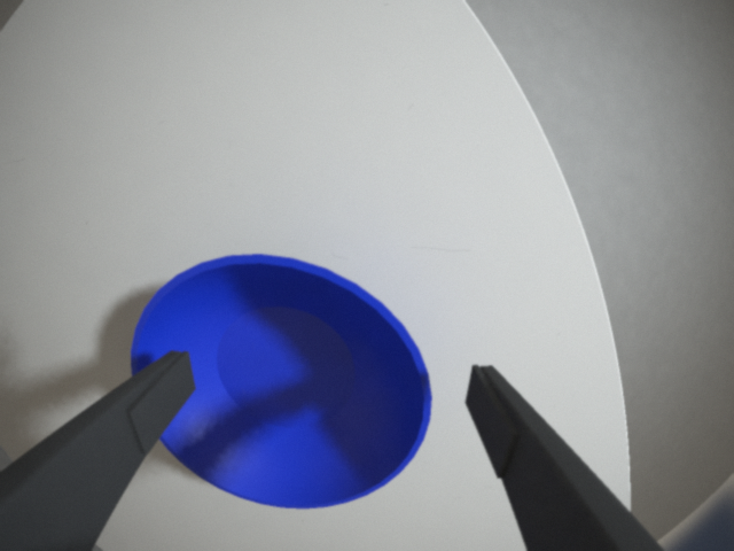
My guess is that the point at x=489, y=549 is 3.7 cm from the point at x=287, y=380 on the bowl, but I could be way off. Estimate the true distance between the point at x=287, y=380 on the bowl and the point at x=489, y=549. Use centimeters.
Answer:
22.4
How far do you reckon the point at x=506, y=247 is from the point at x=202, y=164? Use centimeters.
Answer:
13.2
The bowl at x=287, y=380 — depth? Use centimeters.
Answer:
14.9
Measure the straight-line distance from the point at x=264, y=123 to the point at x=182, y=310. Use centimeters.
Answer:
8
